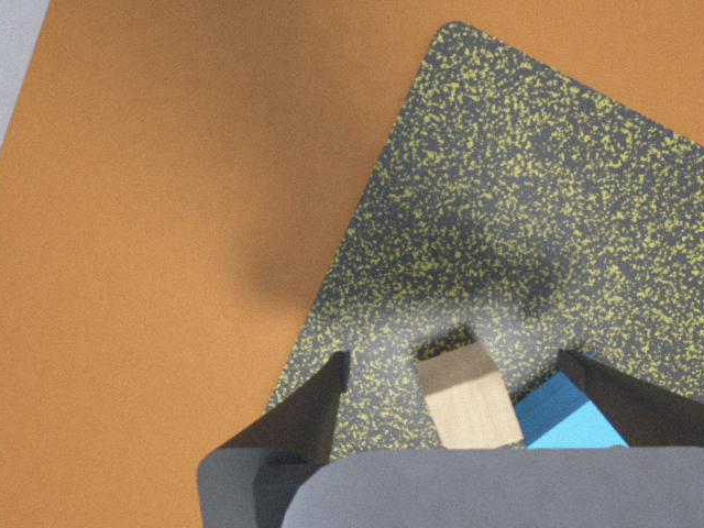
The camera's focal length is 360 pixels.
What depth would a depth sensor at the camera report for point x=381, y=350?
Approximately 17.1 cm
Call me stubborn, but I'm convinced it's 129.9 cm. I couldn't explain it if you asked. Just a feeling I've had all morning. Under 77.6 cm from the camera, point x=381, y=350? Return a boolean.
True
